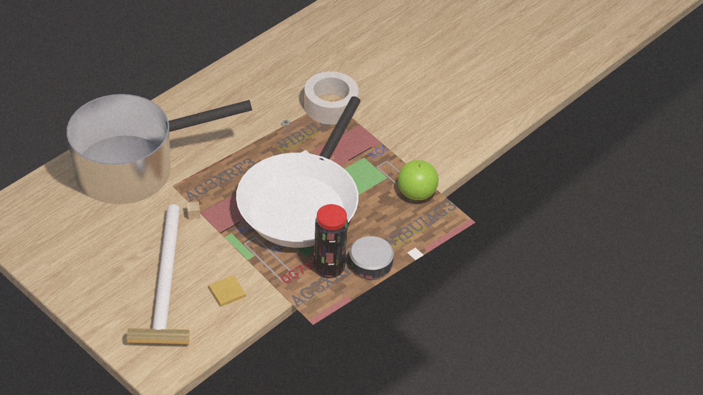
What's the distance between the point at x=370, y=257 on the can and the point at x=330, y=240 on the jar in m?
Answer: 0.11
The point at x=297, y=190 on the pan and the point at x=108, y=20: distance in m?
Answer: 1.71
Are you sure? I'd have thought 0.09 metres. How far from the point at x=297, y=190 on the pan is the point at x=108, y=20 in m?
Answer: 1.71
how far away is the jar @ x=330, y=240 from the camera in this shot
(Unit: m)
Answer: 2.51
